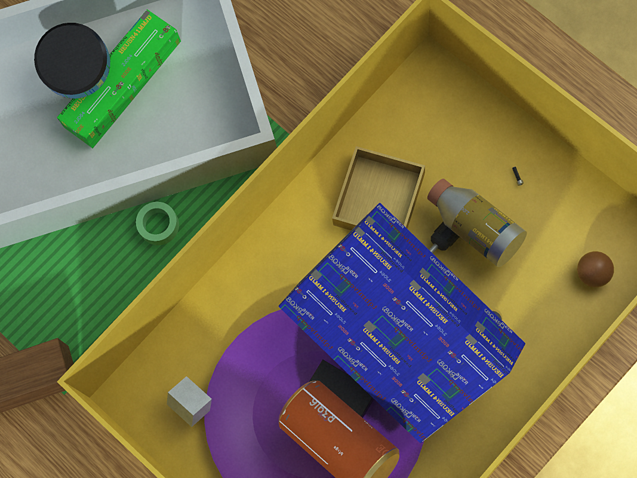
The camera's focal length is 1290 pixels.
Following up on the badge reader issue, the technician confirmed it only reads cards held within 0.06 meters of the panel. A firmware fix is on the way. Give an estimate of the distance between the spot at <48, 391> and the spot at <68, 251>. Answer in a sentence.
The distance is about 0.17 meters.
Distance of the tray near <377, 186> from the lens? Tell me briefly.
Looks like 1.51 meters.
